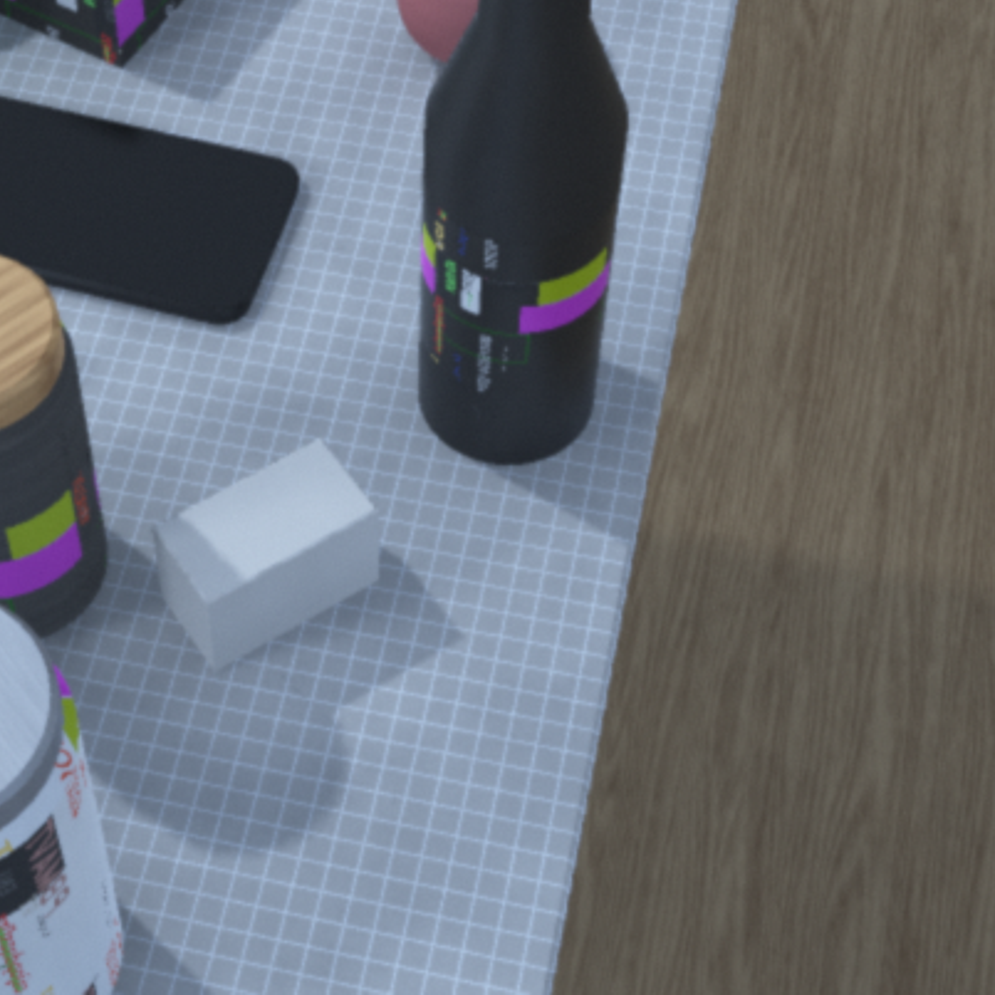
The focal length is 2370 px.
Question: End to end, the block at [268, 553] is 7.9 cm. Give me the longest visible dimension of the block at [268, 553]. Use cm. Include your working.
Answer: Real span = 7.9 cm (your figure)
There's nothing to calculate: the length is 7.9 cm.
